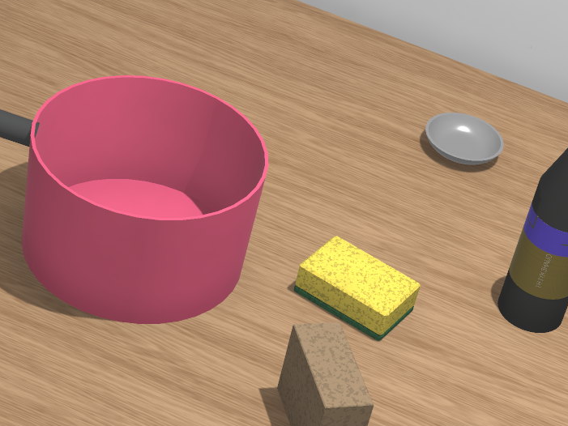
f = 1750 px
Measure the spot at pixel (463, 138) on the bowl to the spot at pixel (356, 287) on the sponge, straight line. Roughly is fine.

about 1 foot

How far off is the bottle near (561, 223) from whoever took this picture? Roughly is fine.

about 5 feet

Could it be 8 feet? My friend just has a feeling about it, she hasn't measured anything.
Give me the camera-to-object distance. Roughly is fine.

about 5 feet

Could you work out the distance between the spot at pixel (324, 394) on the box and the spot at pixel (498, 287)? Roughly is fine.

about 1 foot

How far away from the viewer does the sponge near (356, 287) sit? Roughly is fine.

about 5 feet

